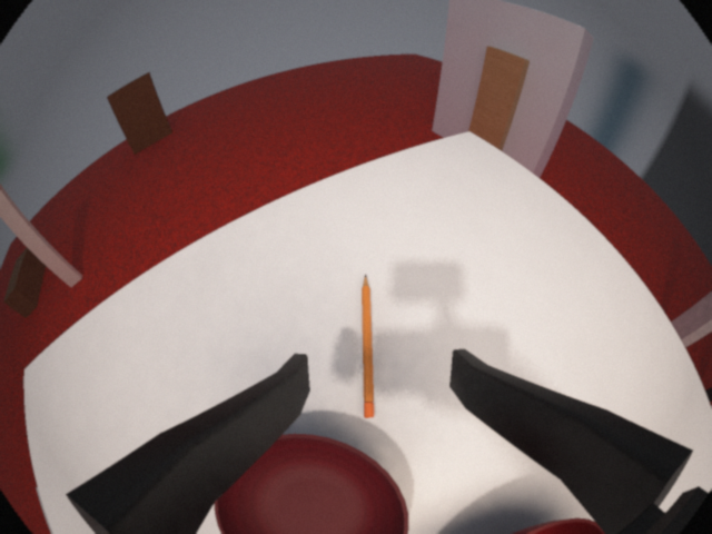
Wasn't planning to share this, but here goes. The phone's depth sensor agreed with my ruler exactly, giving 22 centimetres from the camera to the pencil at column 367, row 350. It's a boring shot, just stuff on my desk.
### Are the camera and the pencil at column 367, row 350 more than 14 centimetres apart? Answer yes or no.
yes

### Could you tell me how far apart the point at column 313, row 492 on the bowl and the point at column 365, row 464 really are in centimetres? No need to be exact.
approx. 6 centimetres

